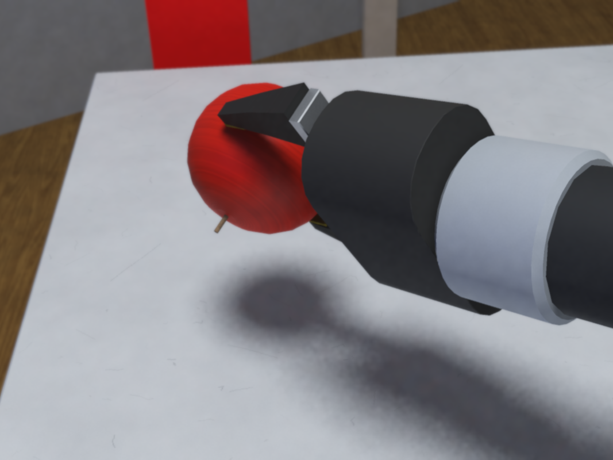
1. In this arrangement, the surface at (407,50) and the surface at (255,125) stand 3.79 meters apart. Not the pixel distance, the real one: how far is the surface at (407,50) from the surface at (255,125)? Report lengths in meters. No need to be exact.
3.79
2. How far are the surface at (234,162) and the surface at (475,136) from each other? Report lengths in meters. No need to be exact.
0.17
